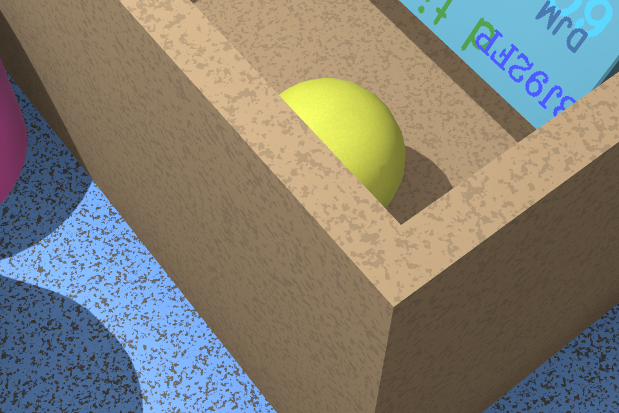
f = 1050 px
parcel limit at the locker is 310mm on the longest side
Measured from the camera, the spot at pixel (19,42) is 396mm away.
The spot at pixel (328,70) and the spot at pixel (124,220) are 110mm apart.
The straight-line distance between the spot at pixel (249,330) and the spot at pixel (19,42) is 146mm.
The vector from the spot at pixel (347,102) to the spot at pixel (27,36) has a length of 116mm.
